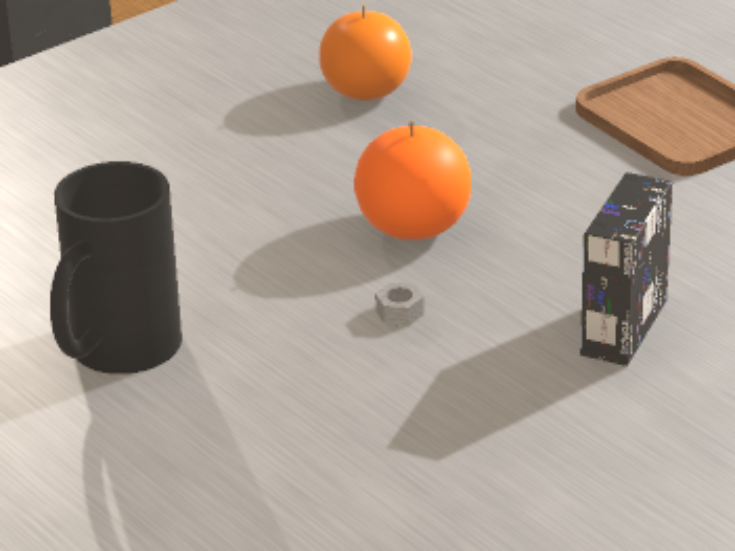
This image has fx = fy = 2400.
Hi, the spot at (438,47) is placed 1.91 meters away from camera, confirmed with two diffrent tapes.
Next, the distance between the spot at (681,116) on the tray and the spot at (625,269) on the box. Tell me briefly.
Straight line: 0.33 meters.

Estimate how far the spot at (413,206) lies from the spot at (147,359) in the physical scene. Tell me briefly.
0.22 meters

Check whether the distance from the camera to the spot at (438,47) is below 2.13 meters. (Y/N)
Y.

